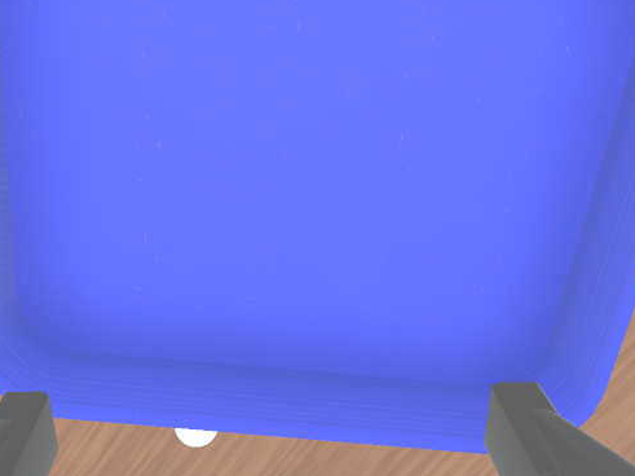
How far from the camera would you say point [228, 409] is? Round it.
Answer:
11 in
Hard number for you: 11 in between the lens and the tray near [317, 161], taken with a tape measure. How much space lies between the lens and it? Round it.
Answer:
11 in
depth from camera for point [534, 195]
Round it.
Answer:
12 in
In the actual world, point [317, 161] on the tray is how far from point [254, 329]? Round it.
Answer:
3 in
